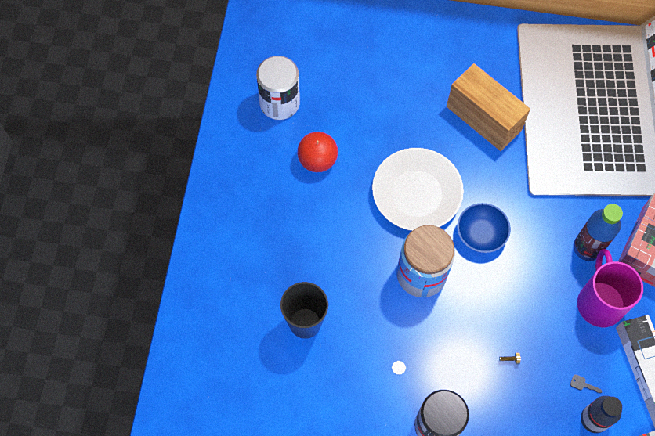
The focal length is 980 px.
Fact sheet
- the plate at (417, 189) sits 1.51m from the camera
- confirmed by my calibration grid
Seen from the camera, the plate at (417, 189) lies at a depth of 1.51m.
